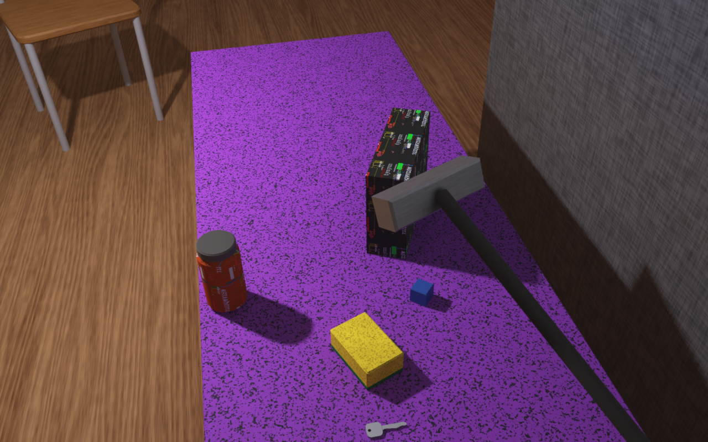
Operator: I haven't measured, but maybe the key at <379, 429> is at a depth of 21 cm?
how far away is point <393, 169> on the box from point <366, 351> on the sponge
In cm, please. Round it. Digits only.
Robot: 28
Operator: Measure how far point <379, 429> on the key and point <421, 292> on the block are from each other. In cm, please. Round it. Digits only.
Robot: 22
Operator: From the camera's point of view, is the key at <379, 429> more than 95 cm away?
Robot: No.
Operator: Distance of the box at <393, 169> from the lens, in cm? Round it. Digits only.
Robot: 96
